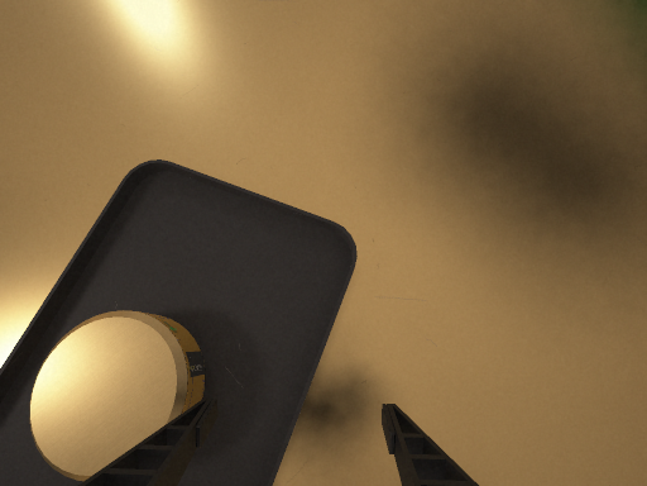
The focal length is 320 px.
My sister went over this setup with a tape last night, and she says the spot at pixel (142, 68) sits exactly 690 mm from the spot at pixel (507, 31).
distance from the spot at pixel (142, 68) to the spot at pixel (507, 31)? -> 690 mm
